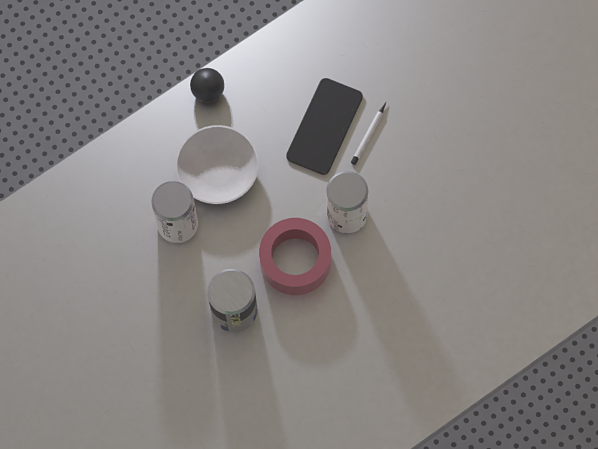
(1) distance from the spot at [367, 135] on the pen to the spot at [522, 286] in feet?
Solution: 1 foot
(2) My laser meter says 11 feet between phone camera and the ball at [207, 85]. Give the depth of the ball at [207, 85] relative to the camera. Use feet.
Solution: 11 feet
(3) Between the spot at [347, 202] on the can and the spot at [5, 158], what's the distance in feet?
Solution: 4 feet
